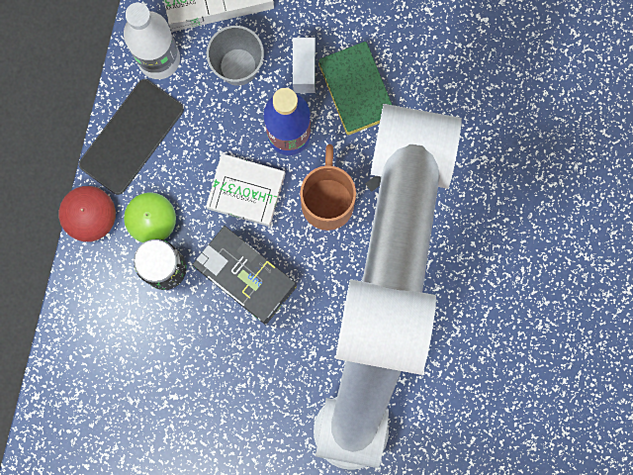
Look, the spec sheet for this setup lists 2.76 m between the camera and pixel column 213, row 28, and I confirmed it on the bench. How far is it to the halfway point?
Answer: 1.38 m.
